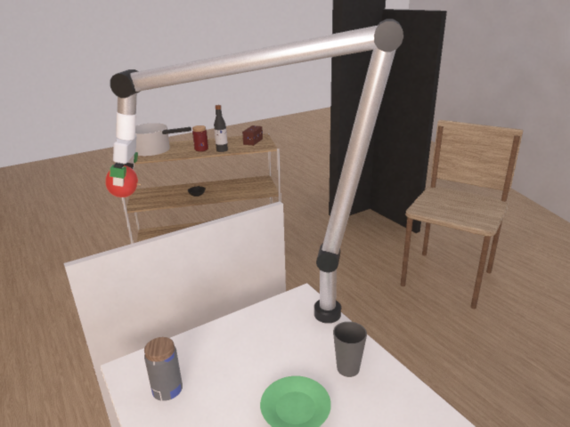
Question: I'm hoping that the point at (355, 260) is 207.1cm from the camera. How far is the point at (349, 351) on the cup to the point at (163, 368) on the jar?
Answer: 40.2cm.

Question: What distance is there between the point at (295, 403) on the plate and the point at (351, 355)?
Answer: 16cm.

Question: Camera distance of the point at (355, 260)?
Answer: 279.1cm.

